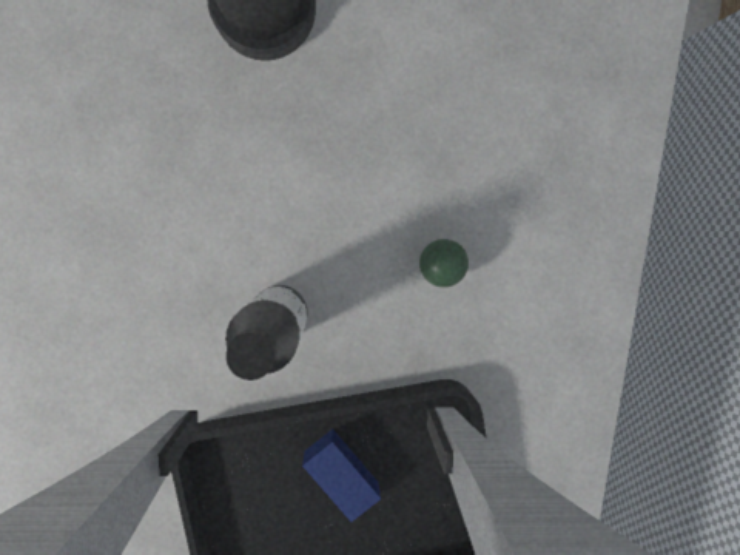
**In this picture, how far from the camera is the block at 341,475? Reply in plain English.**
44.4 cm from the camera.

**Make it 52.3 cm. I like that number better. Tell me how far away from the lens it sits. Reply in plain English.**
The depth is 44.4 cm.

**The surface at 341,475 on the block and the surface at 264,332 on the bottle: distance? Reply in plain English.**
Just about 19.7 cm.

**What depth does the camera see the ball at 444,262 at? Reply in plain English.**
It's roughly 41.9 cm from the lens.

